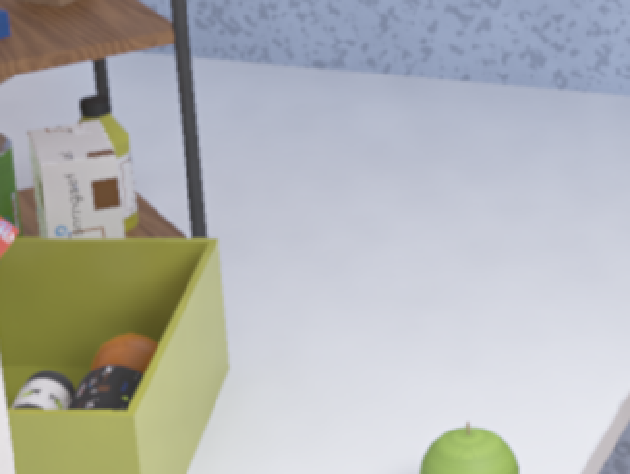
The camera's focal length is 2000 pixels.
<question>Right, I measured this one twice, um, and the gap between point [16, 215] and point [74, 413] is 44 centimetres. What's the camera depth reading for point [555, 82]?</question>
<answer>~185 centimetres</answer>
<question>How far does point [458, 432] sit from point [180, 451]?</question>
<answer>~18 centimetres</answer>
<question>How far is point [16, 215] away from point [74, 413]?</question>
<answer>44 centimetres</answer>
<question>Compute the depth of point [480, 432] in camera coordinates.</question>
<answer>~116 centimetres</answer>
